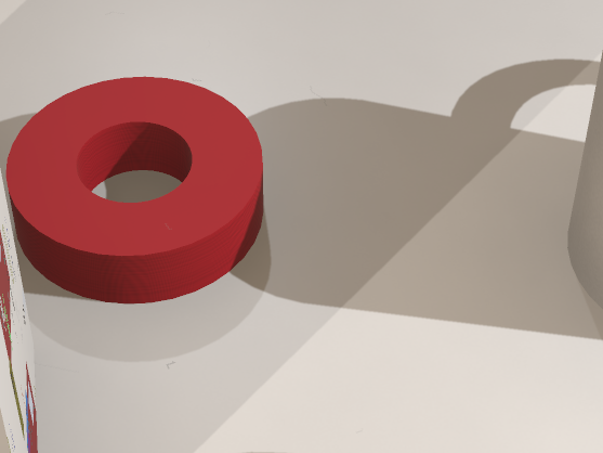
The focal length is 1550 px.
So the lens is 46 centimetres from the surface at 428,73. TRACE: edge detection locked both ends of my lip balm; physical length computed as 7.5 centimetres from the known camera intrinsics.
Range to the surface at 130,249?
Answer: 38.5 centimetres
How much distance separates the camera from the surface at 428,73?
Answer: 46 centimetres
